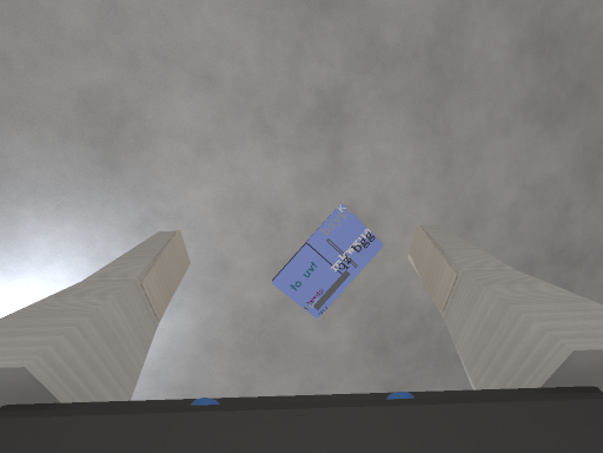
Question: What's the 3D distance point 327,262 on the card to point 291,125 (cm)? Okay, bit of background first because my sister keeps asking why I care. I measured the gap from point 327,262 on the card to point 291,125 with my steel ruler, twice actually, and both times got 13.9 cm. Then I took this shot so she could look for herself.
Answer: 13.9 cm

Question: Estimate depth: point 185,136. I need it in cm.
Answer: about 22.3 cm

